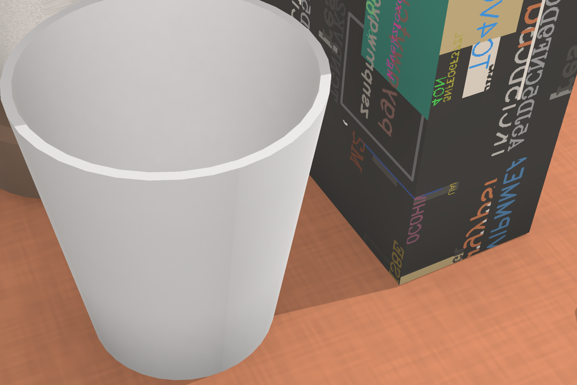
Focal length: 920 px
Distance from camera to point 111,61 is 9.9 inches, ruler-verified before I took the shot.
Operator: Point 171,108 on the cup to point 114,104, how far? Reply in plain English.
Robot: The vector from point 171,108 on the cup to point 114,104 has a length of 0.7 inches.
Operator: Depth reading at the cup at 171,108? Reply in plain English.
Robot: The scene depth at the cup at 171,108 is 10.5 inches.
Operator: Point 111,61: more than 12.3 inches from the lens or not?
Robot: No
